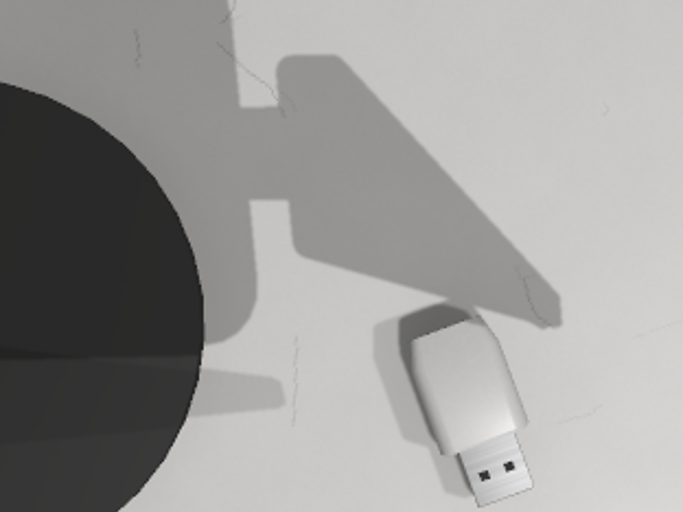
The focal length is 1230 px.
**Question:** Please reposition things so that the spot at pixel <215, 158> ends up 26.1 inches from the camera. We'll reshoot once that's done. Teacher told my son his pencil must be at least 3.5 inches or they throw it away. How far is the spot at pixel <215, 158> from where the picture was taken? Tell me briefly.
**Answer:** About 10.1 inches.

